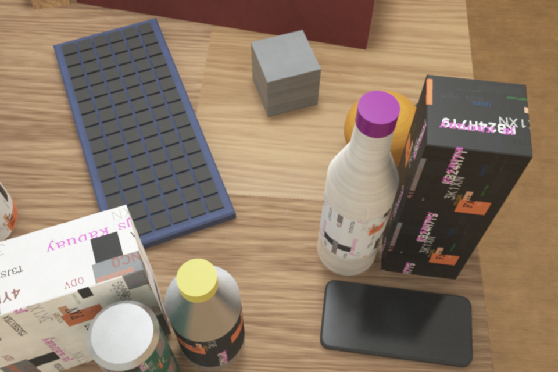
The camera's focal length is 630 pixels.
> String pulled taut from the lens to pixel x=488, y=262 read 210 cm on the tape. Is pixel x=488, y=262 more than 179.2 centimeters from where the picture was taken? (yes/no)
yes
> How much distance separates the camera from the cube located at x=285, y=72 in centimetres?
89.5 centimeters
